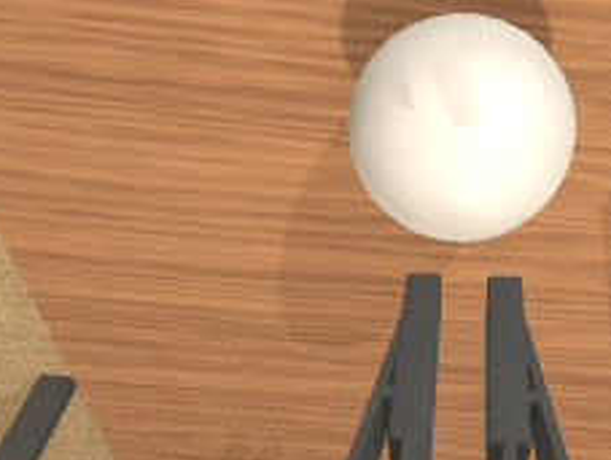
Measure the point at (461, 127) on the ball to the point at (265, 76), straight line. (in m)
Between the point at (461, 127) on the ball and the point at (265, 76), the distance is 0.095 meters.
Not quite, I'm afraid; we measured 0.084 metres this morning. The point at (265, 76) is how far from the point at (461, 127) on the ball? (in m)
Measured point to point, the point at (461, 127) on the ball and the point at (265, 76) are 0.084 meters apart.
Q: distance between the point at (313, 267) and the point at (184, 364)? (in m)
The 3D distance between the point at (313, 267) and the point at (184, 364) comes to 0.103 meters.
